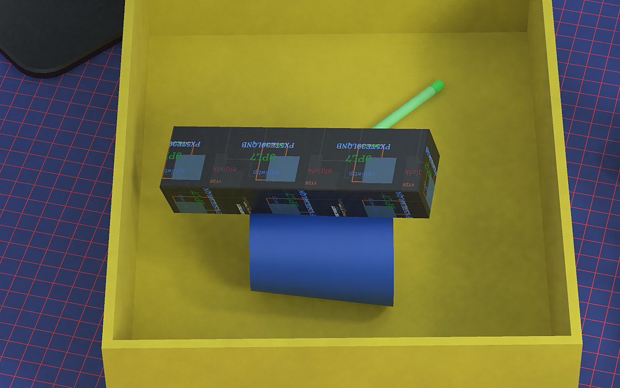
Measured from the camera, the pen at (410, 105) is 1.89 meters away.
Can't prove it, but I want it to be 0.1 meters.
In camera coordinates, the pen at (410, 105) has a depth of 1.89 meters.
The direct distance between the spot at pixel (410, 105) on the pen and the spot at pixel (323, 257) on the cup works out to 0.21 meters.
